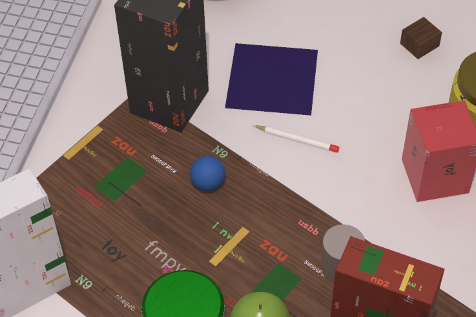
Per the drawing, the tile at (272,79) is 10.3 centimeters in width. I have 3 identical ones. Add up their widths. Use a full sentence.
That would be 30.9 centimeters.
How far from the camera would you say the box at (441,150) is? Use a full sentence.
Relative to the camera, the box at (441,150) sits at a depth of 116.8 centimeters.
